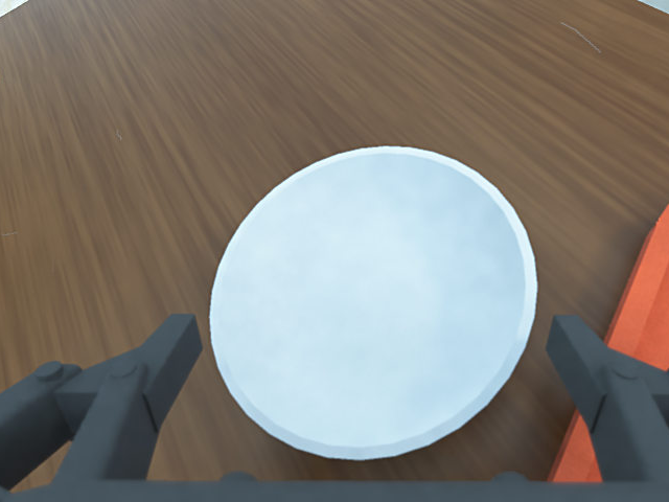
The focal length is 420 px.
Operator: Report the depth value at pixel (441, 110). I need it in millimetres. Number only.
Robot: 191
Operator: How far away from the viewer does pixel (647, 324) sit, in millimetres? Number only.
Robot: 123
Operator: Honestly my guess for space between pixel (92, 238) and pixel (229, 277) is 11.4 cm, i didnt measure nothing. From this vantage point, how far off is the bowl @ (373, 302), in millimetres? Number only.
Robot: 153
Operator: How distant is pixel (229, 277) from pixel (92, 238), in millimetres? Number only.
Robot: 105
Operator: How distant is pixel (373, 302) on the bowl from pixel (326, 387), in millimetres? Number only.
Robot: 33
